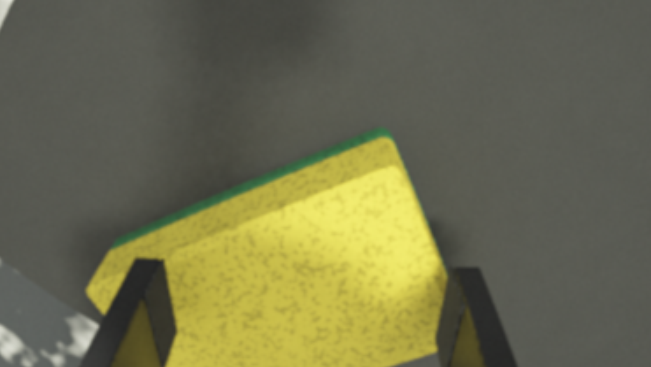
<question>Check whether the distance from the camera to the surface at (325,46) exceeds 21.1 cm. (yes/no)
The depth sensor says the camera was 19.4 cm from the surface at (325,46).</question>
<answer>no</answer>
